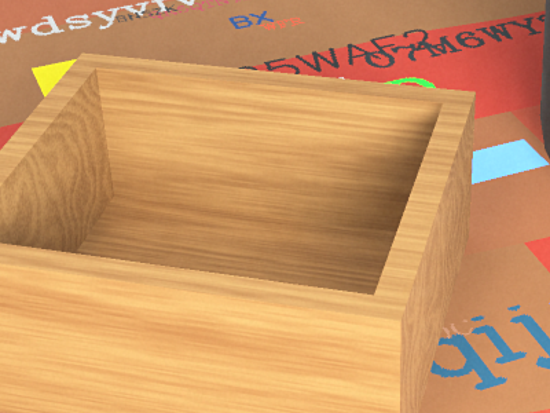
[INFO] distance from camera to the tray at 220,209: 31.8 cm
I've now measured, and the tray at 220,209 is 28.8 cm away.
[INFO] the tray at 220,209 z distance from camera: 28.8 cm
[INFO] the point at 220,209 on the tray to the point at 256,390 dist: 7.4 cm
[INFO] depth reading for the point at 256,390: 22.1 cm
